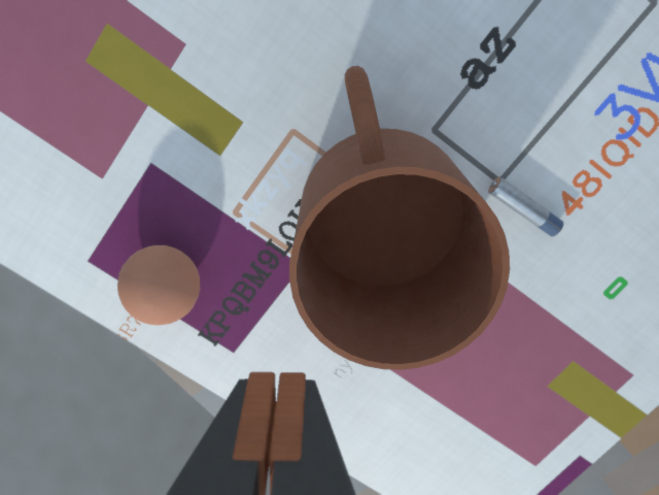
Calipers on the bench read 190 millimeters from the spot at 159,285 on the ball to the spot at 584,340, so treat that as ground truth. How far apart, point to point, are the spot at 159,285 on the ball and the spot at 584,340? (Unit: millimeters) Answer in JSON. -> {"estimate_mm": 190}
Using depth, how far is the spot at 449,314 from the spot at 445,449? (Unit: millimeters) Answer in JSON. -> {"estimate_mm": 109}
